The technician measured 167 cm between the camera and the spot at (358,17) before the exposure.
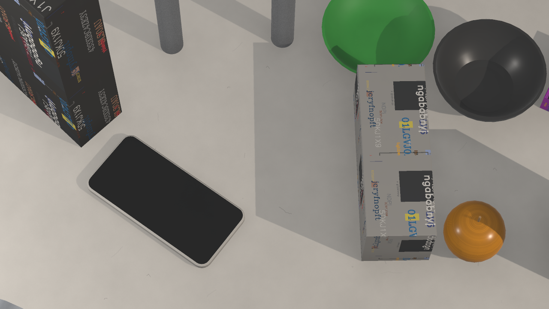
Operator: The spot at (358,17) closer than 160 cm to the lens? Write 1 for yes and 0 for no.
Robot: 0
